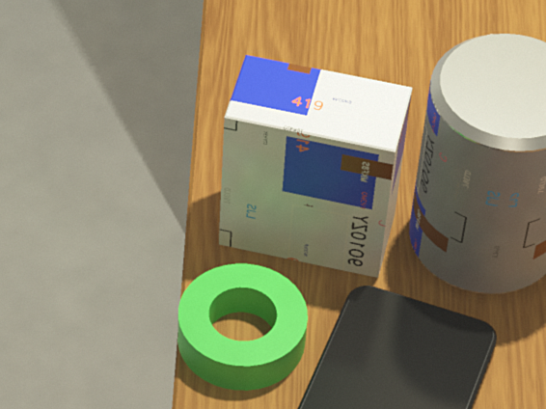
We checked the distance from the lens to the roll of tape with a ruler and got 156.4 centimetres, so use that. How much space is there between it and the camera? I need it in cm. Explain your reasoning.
Distance = 156.4 cm, as given
No estimate is needed, so the answer is 156.4 cm.
